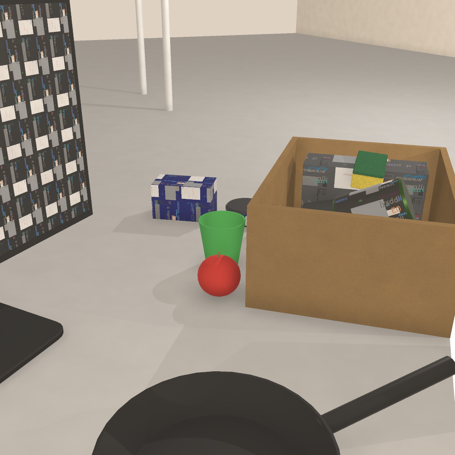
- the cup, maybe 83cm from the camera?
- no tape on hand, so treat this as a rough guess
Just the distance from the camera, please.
91cm
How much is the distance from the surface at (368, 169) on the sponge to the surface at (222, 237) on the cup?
29.7cm
